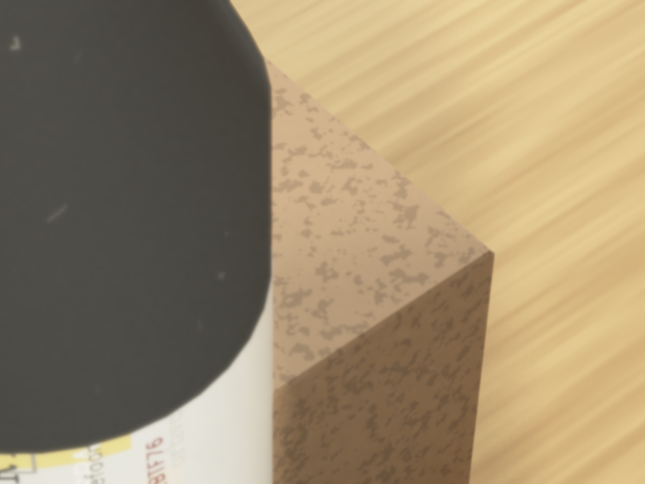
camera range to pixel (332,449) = 45.9 cm
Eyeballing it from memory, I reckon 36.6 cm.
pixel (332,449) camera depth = 45.9 cm
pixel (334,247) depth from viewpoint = 45.5 cm
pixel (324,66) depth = 61.1 cm
